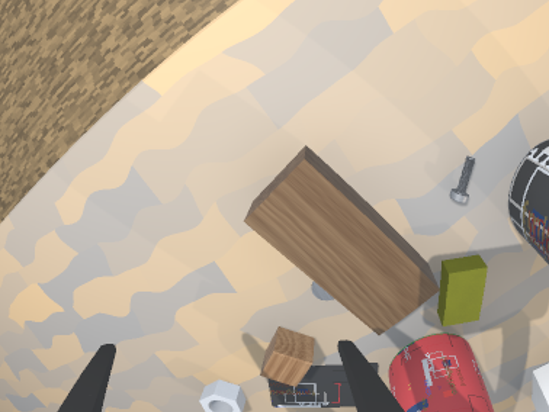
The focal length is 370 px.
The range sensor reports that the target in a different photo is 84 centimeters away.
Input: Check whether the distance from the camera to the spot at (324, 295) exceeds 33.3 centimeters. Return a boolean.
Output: false
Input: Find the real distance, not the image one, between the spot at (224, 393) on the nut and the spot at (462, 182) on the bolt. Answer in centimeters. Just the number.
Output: 23
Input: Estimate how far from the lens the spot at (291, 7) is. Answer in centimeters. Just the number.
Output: 17.1
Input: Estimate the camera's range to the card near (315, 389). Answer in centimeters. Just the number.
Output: 27
